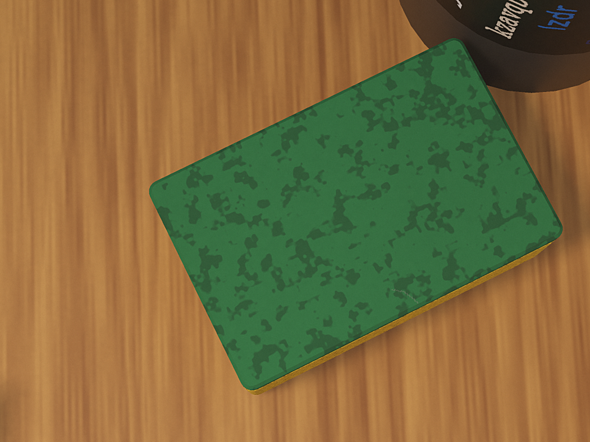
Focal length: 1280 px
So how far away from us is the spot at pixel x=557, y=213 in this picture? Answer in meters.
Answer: 0.397
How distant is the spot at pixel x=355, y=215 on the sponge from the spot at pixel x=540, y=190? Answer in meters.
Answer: 0.053
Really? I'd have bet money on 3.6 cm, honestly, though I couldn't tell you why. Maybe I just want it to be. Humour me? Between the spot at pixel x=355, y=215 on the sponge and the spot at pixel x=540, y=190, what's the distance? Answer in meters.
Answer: 0.053
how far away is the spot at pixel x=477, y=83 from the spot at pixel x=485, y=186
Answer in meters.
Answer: 0.03
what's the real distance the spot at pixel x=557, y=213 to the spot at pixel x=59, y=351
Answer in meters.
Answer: 0.16
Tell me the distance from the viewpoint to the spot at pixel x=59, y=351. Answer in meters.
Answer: 0.391
